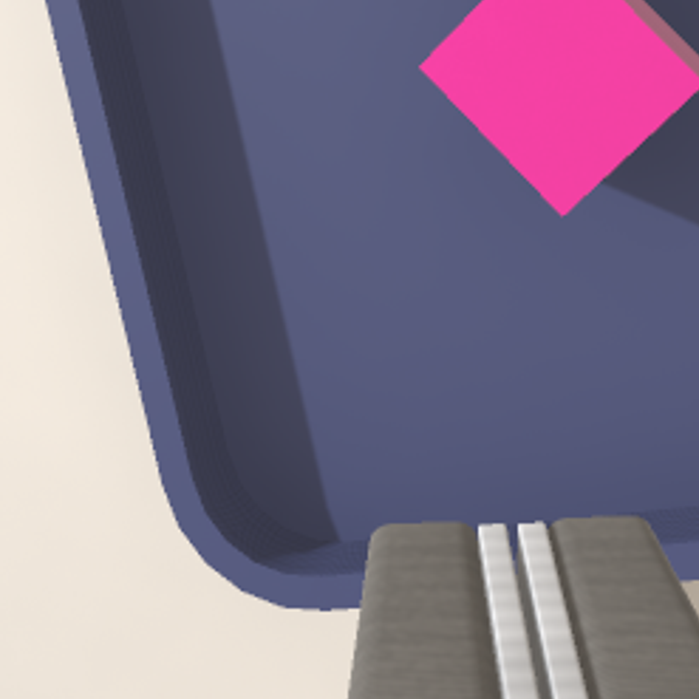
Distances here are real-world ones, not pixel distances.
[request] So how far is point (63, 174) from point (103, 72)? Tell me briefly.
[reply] Estimated: 4 centimetres.
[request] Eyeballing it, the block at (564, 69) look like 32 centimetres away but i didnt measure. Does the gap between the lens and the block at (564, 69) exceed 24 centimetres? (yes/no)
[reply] No
